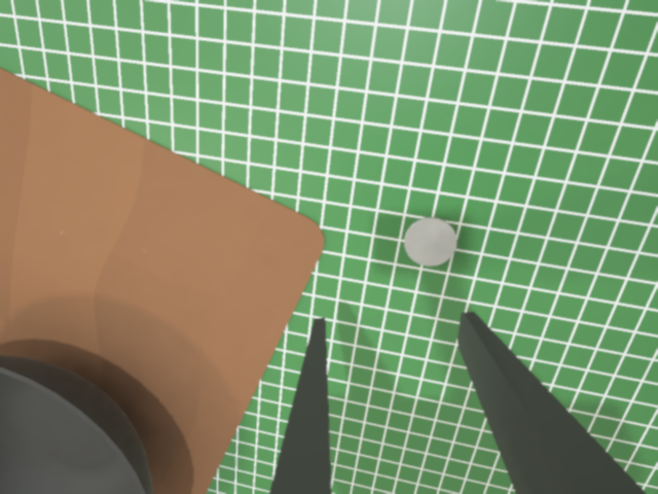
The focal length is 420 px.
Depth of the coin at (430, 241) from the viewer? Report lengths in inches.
6.4in.
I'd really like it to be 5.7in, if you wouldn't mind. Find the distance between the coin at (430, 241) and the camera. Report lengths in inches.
6.4in.
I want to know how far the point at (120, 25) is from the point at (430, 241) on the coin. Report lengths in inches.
5.6in.
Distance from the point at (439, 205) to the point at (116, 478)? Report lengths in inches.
9.3in.
